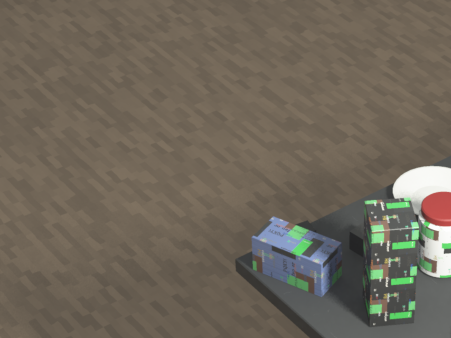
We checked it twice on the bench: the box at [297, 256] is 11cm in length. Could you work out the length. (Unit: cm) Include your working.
True size ≈ 11.0 cm, as given
There's nothing to calculate: the length is 11.0 cm.
